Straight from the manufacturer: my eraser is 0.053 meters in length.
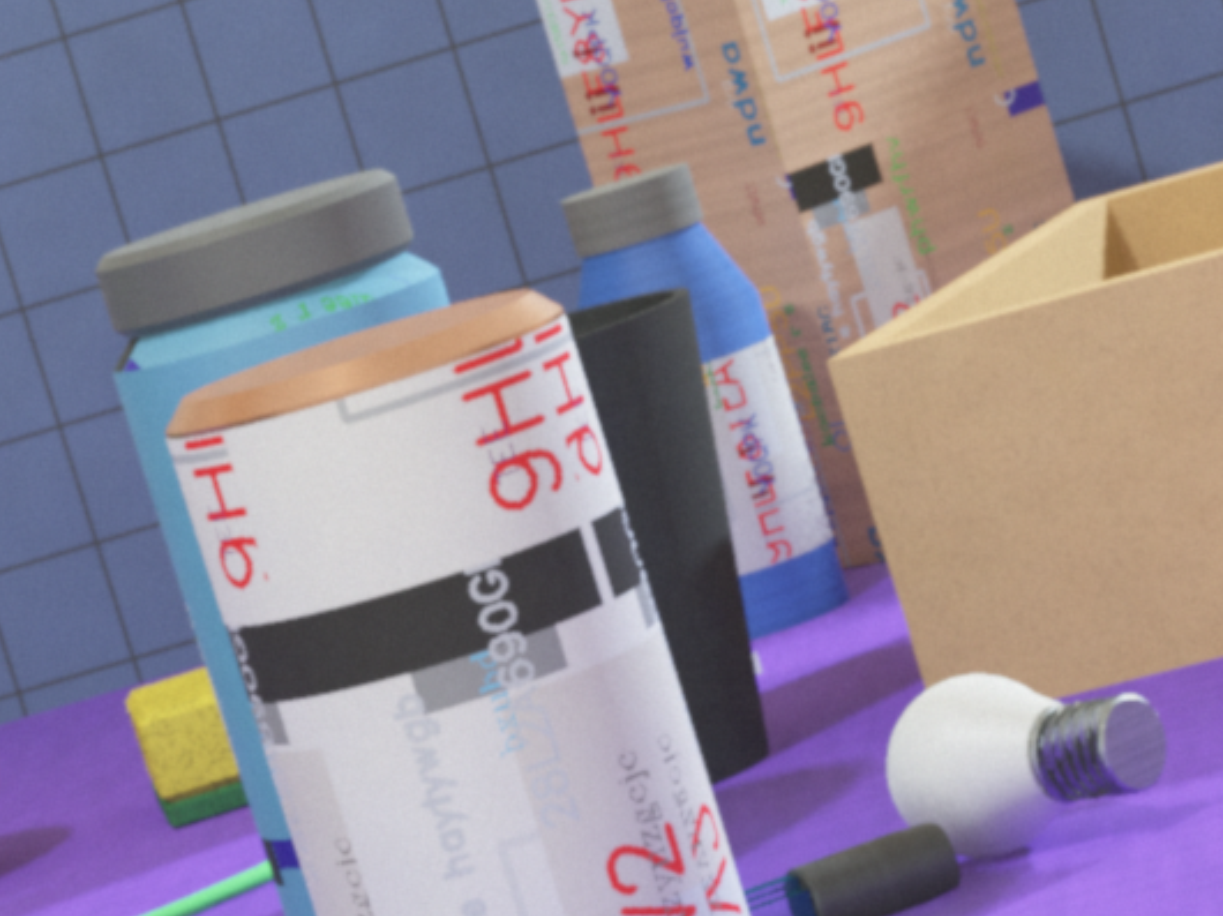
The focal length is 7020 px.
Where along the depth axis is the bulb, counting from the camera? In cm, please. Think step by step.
Actual size ≈ 2.7 cm
Endpoints: (988, 676), (1053, 817)
Size in the image = √((1053 − 988)² + (817 − 676)²) = 155 px
Distance from the camera = focal length × actual size / size in the image = 7020 × 2.7 / 155 = 122.3 cm
